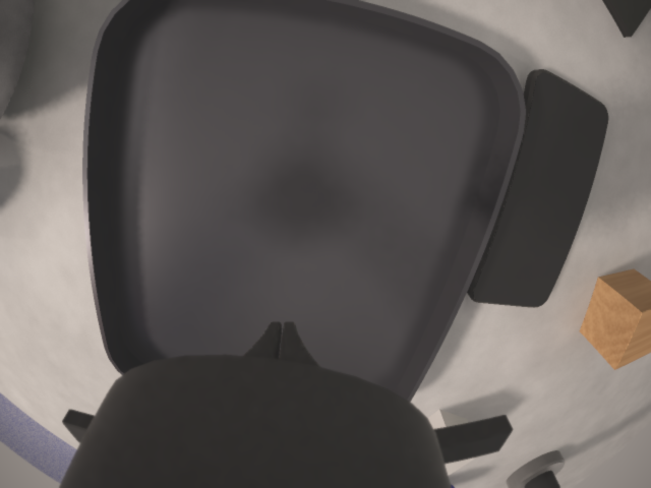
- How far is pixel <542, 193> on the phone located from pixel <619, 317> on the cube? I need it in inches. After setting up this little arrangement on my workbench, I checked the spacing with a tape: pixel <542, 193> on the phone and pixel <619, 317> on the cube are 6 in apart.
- 6 in
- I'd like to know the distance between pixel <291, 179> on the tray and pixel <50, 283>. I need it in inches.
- Approximately 10 in
